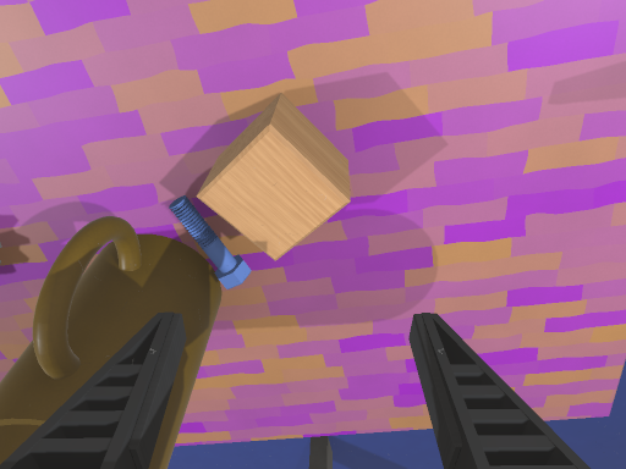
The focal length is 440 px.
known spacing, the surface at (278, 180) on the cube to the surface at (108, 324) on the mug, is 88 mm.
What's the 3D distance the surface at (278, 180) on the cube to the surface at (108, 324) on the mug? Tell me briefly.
Using the given value, 88 mm.
